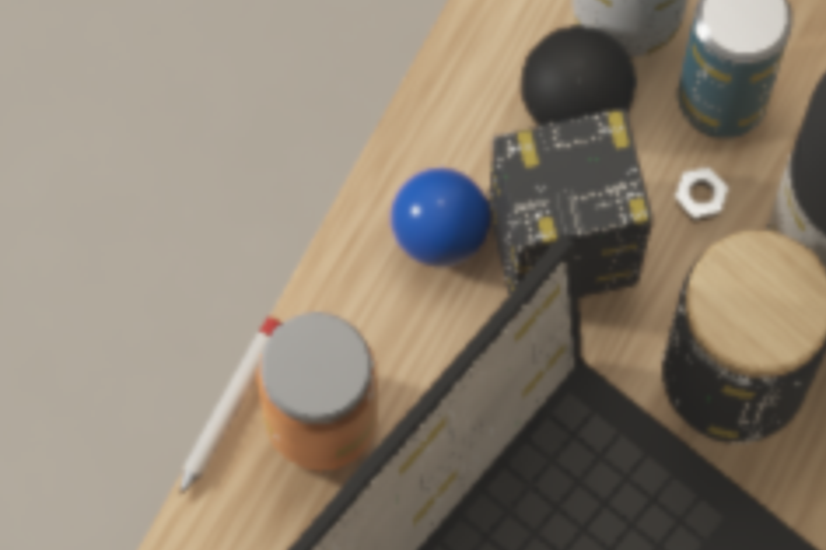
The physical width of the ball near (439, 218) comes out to 0.05 m.
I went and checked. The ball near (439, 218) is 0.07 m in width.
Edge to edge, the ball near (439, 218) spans 0.07 m.
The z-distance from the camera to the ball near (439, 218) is 2.43 m.
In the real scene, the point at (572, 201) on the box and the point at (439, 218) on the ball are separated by 0.13 m, point to point.
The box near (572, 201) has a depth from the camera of 2.33 m.
